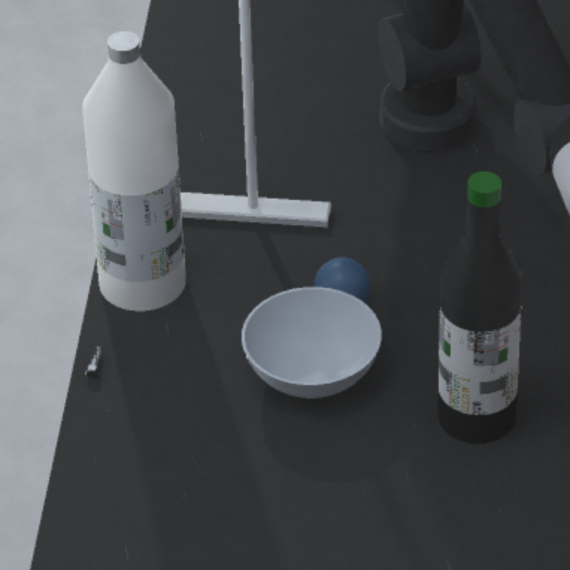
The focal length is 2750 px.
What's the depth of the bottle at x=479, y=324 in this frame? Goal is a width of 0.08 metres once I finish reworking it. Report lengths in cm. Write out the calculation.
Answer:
Real size ~ 7.3 cm
Endpoints: (441, 307), (520, 309)
Size in the image = sqrt((520 - 441)**2 + (309 - 307)**2) = 79 px
Distance from the camera = focal length * real size / size in the image = 2750 * 7.3 / 79 = 254.1 cm
